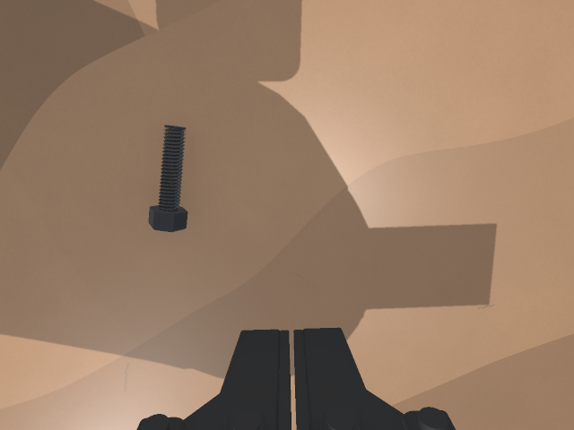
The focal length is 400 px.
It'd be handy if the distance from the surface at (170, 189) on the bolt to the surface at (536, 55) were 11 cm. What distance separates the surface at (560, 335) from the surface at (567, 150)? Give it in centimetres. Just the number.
6
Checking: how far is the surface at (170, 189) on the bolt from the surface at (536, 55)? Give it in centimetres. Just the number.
10.7
